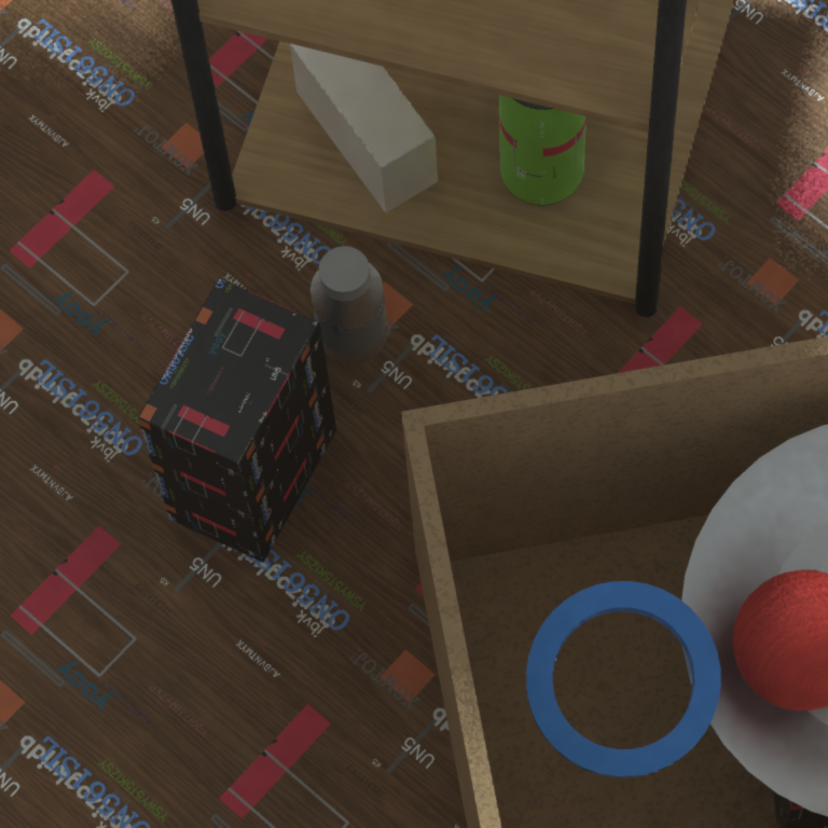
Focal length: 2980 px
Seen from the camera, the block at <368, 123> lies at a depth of 6 ft.
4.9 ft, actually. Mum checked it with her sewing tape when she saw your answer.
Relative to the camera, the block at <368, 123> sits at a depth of 4.9 ft.
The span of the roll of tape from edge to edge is 0.3 ft.
